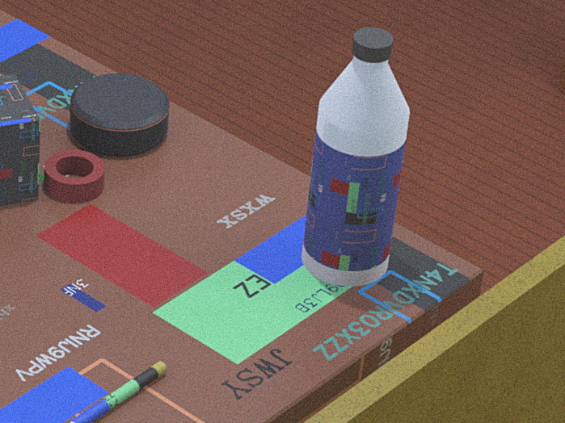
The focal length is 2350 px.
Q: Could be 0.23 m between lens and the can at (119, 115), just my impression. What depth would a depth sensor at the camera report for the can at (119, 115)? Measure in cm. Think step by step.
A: Physical size ≈ 8.4 cm
Edges: (69, 115), (168, 115)
Size in pixels = 168 - 69 = 99 px
Distance = focal length × physical size / size in pixels = 2350 × 8.4 / 99 = 199.4 cm
